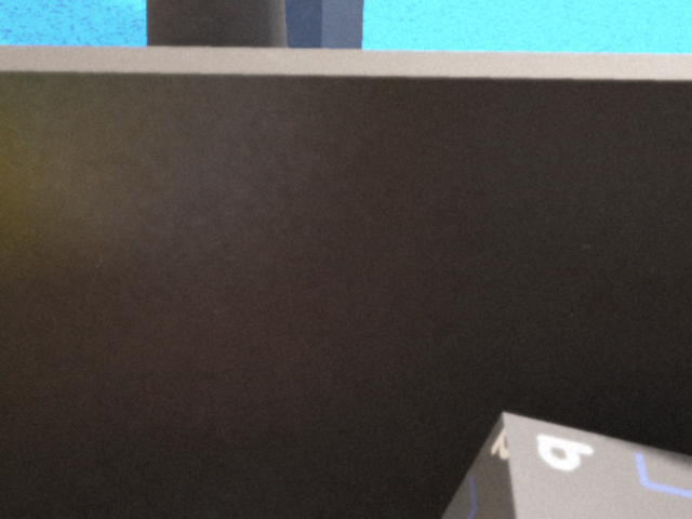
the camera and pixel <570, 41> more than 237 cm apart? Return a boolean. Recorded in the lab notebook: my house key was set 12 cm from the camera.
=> False
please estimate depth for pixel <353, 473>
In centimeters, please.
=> Approximately 30.3 cm
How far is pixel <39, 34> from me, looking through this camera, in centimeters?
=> Approximately 197.9 cm
